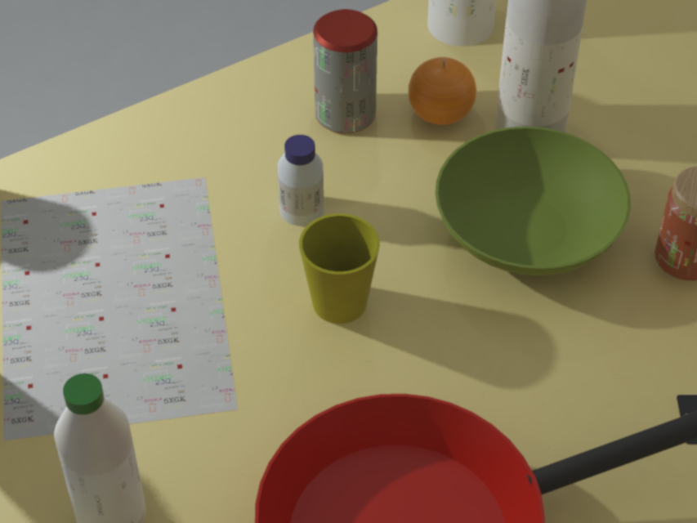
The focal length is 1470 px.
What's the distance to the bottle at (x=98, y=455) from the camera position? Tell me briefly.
114.5 centimetres, roughly.
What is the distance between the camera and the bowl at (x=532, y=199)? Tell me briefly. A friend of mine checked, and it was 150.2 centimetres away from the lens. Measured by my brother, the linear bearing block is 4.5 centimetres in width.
Depth: 150.2 centimetres.
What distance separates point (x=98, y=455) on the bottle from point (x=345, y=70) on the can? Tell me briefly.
52.9 centimetres
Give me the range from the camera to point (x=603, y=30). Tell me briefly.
The camera is 168.1 centimetres from point (x=603, y=30).
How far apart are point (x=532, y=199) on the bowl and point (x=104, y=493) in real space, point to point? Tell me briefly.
Straight line: 55.8 centimetres.
